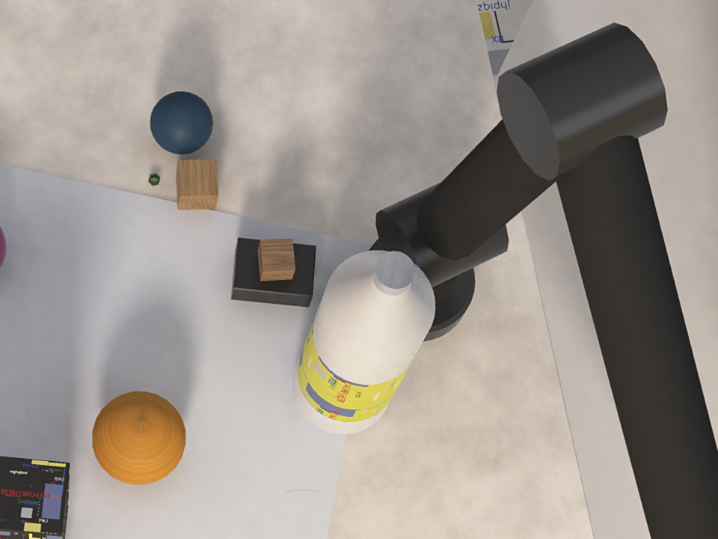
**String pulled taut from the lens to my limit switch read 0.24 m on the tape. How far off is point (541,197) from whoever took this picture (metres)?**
2.29

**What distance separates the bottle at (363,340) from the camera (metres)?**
1.64

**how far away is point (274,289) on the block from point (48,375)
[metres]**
0.21

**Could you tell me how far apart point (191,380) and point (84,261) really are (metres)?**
0.14

